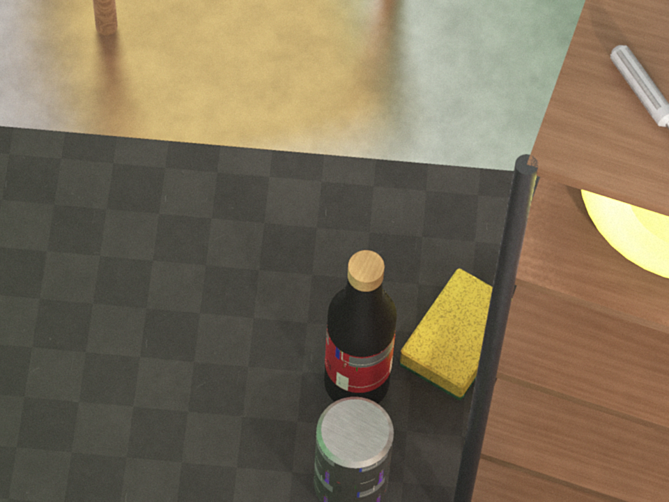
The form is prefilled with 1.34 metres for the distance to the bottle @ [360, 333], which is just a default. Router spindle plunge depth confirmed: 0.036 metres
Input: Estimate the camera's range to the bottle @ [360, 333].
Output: 2.18 metres
